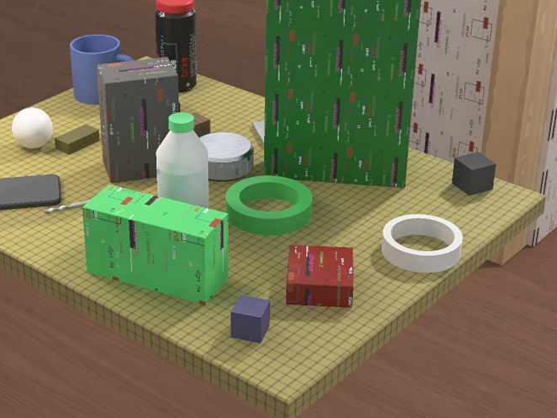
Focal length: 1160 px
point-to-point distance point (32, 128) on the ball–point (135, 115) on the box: 0.18m
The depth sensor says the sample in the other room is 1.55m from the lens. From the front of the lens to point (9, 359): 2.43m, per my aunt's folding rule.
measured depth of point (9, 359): 2.43m
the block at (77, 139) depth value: 1.62m
